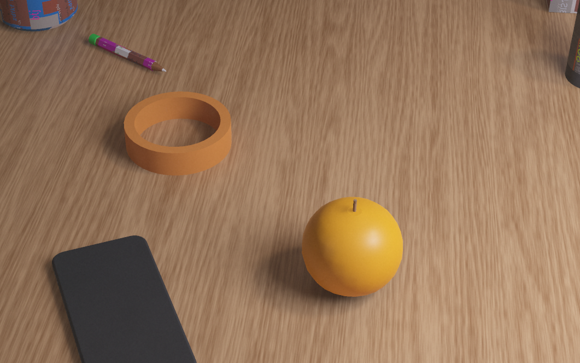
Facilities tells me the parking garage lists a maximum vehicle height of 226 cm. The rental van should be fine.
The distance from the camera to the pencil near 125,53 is 106.6 cm.
